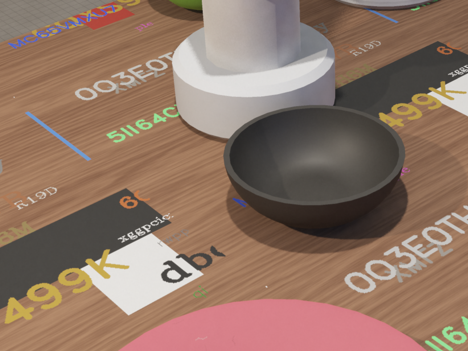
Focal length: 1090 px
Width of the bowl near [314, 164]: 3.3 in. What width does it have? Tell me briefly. 3.3 in wide.
